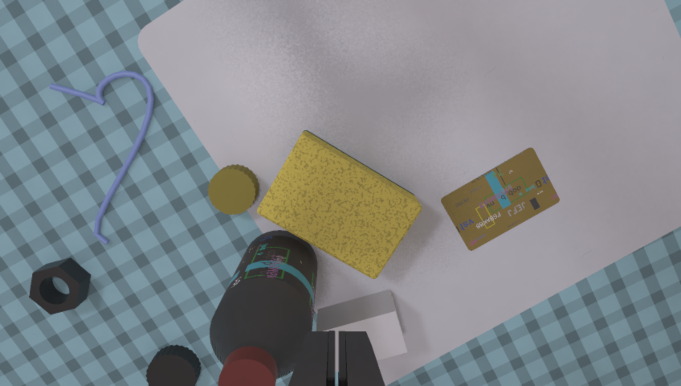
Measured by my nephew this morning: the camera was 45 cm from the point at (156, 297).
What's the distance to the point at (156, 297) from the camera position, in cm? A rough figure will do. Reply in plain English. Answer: In camera coordinates, the point at (156, 297) has a depth of 45 cm.
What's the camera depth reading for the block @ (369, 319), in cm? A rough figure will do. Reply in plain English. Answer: The range from the camera to the block @ (369, 319) is 41 cm.
